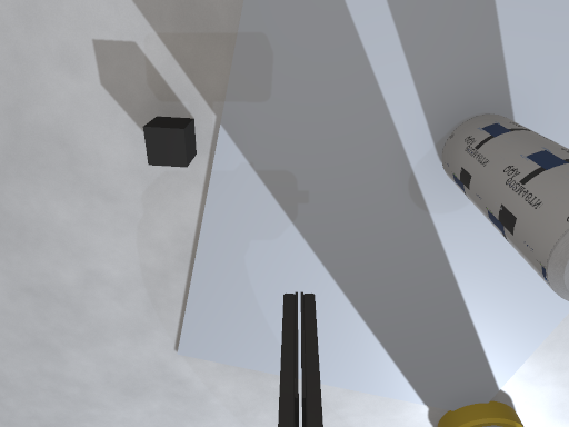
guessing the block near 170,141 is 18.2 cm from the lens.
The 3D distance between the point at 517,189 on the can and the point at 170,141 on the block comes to 20.1 cm.
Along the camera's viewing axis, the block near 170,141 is 23.9 cm out.
